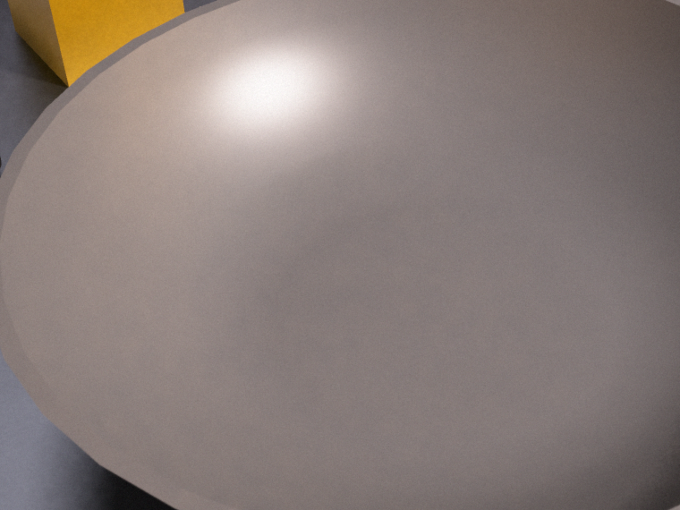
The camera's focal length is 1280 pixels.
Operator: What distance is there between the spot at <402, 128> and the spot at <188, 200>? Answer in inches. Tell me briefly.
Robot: Approximately 1.9 inches.
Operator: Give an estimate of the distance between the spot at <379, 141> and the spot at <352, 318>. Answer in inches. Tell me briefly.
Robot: roughly 1.9 inches
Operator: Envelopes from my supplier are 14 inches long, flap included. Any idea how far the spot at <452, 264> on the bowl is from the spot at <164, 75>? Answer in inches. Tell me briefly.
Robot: Roughly 2.7 inches in a straight line.
